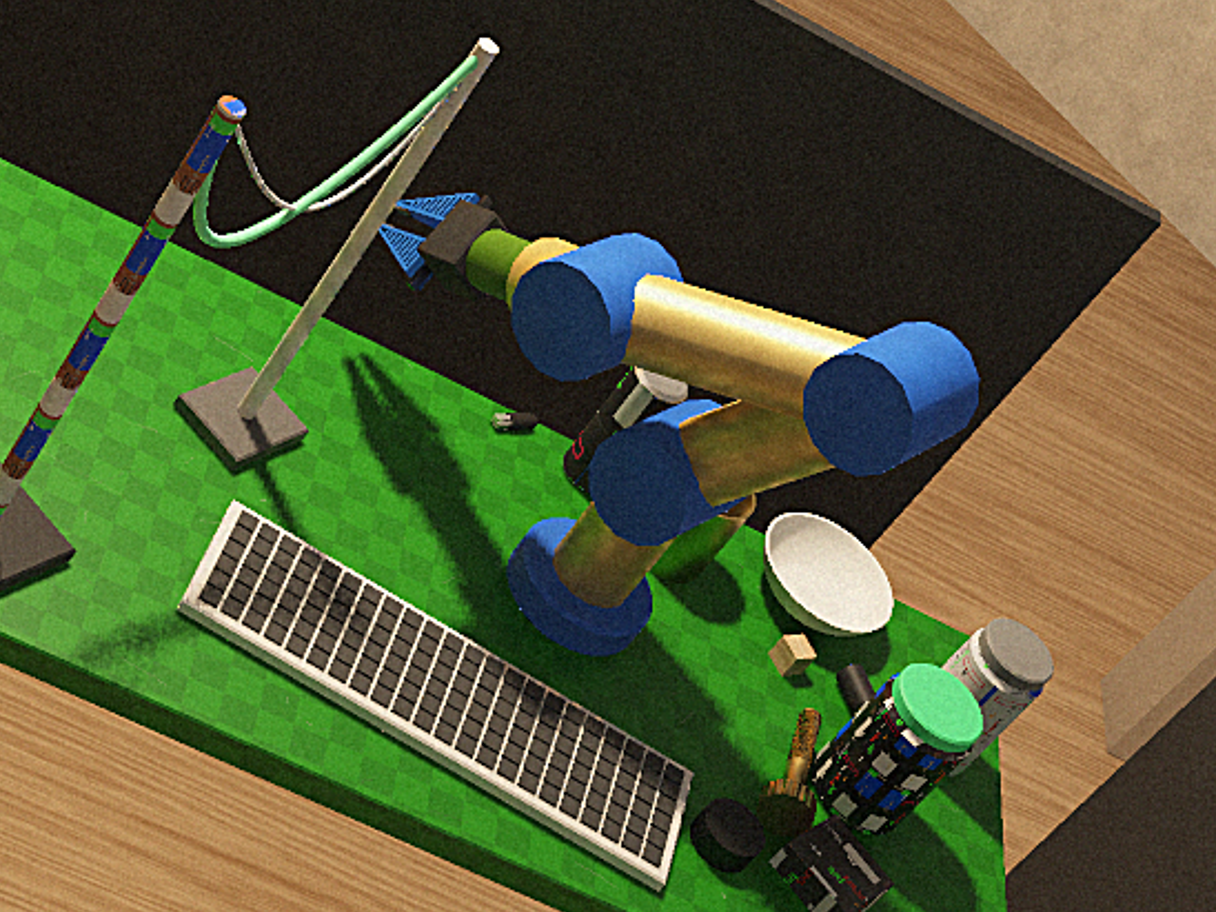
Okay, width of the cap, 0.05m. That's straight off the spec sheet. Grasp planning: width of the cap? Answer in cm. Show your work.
Actual size = 5.0 cm (given)
Answer: 5.0 cm
